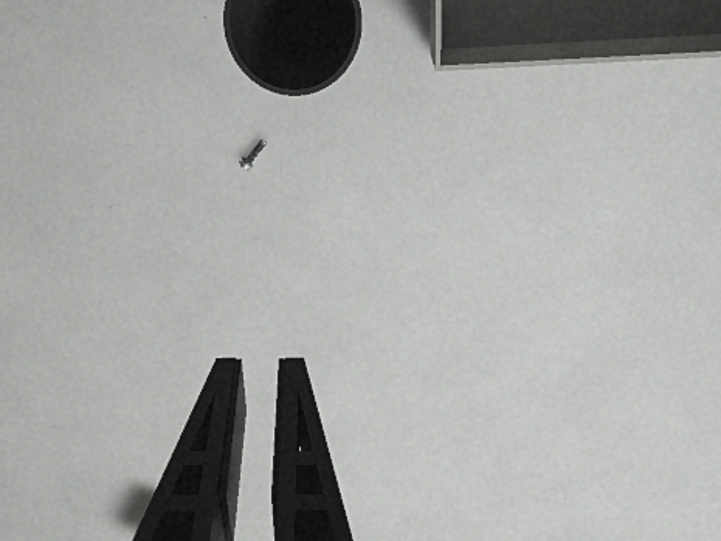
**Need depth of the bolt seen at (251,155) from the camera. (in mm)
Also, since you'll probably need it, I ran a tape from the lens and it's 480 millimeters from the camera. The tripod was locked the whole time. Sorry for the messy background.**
480 millimeters

